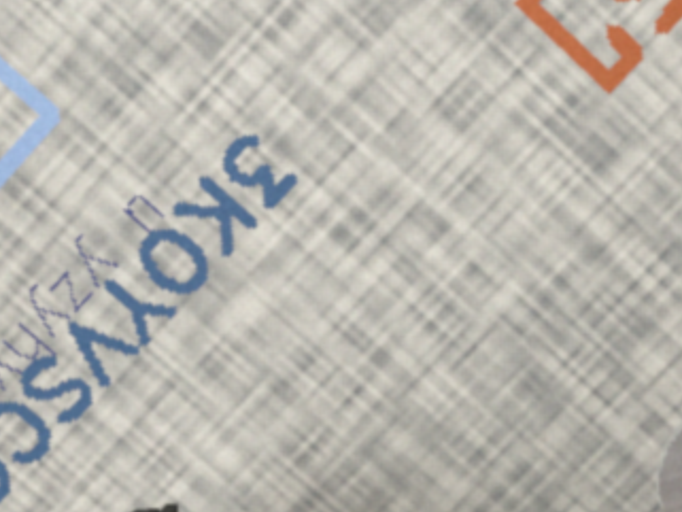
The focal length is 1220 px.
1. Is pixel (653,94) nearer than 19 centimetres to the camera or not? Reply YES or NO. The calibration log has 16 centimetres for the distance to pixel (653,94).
YES
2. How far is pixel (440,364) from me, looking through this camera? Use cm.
17 centimetres
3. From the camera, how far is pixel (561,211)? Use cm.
17 centimetres
